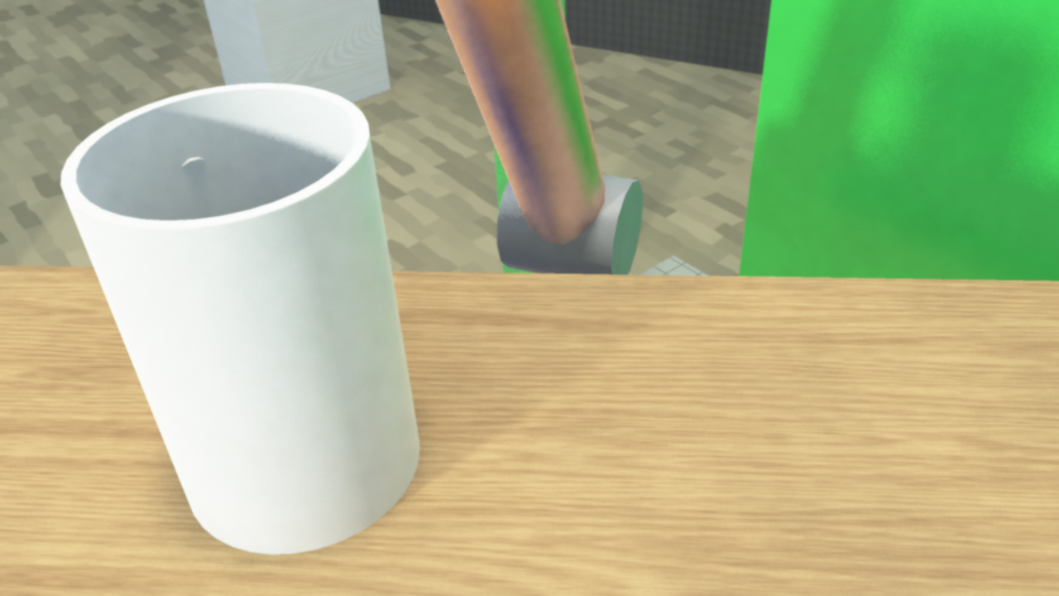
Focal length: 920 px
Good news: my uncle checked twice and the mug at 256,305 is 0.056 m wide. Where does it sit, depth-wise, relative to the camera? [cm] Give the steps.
Actual size = 5.6 cm (from the question)
Opposite edges: (135, 367), (390, 264)
Apparent size = √((390 − 135)² + (367 − 264)²) = 275 px
Distance from the camera = focal length × actual size / apparent size = 920 × 5.6 / 275 = 18.7 cm
